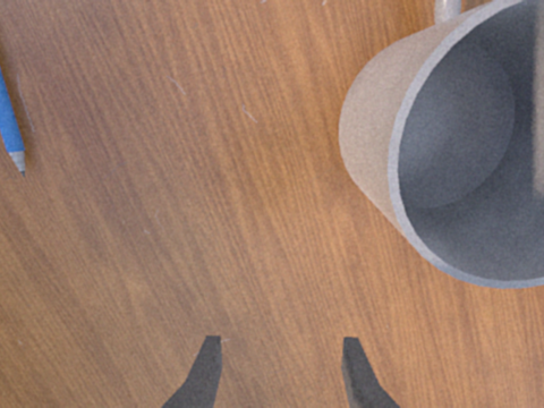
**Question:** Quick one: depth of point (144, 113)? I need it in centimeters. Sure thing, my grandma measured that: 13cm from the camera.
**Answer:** From what you told me, 13 cm.

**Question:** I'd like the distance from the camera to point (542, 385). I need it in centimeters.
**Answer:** It's 16.9 cm away.

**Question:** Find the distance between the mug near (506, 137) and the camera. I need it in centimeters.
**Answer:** 12.9 cm from the camera.

